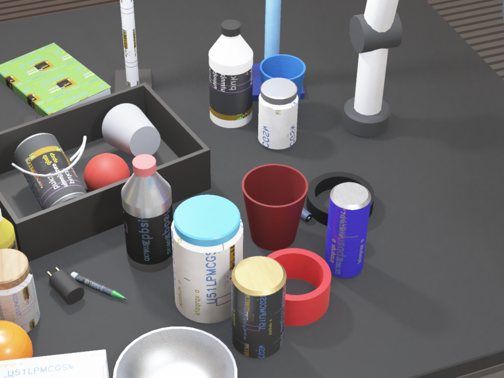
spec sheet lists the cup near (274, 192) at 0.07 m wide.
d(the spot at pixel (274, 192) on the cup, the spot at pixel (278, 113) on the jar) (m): 0.13
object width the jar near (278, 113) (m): 0.05
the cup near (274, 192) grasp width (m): 0.07
